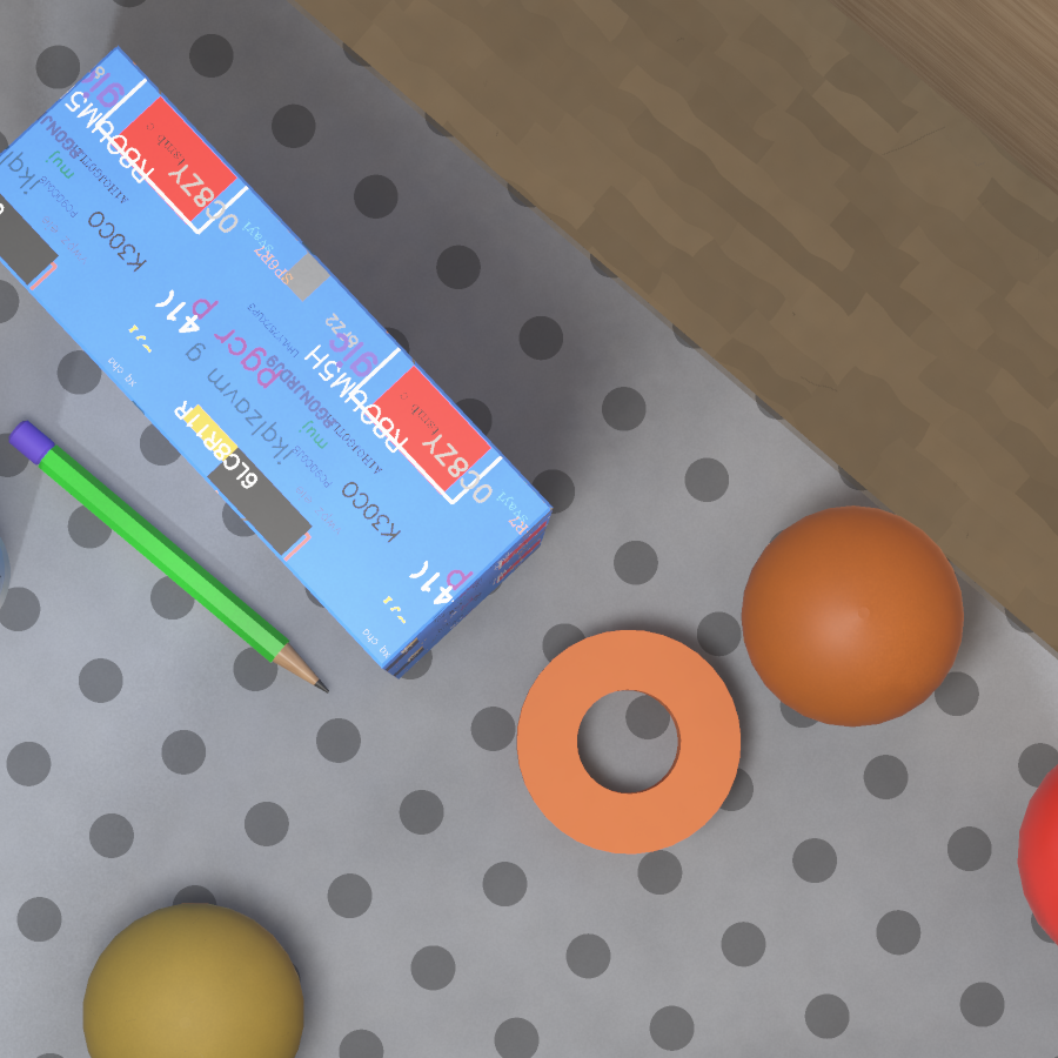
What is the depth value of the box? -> It's 95.8 cm away.
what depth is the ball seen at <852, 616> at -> It's roughly 109.3 cm from the lens.
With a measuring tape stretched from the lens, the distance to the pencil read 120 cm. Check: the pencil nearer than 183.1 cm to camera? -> Yes.
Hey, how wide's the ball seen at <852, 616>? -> 6.9 cm wide.
